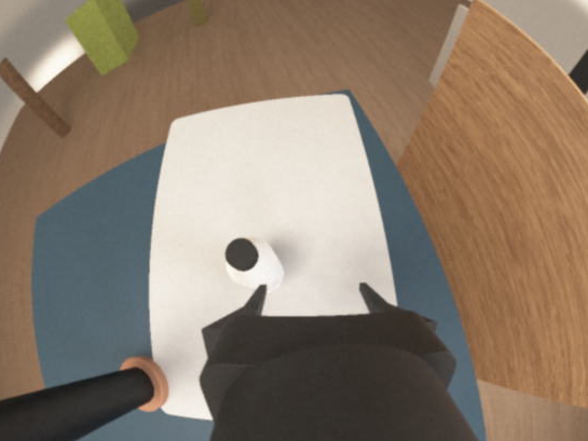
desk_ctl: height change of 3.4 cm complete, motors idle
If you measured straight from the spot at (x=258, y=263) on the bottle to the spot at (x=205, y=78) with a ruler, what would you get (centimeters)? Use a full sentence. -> A string stretched from the spot at (x=258, y=263) on the bottle to the spot at (x=205, y=78) would measure 188.5 cm.
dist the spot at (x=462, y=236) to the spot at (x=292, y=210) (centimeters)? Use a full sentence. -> As the crow flies, the spot at (x=462, y=236) to the spot at (x=292, y=210) is 52.5 cm.
